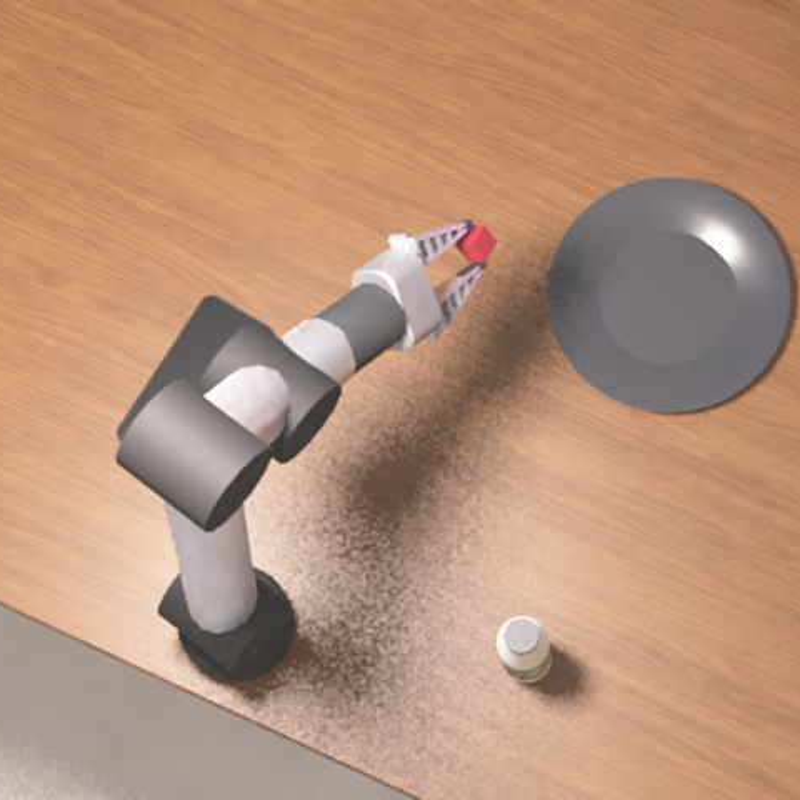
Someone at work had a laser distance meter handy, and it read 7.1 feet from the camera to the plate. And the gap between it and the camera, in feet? 7.1
